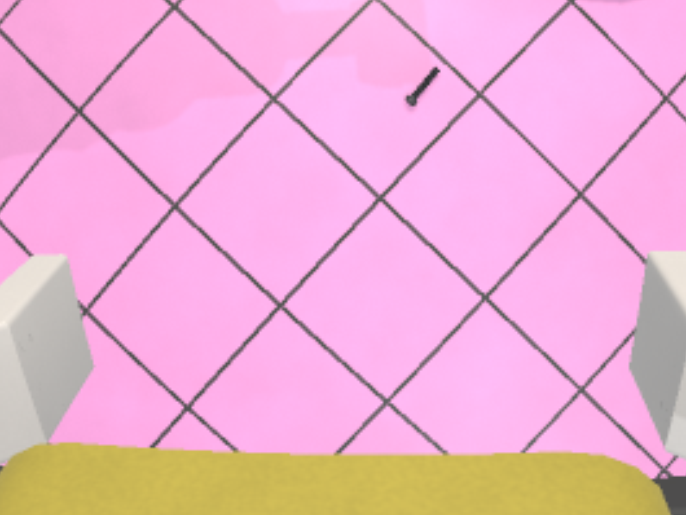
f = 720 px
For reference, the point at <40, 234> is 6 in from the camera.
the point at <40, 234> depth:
6 in
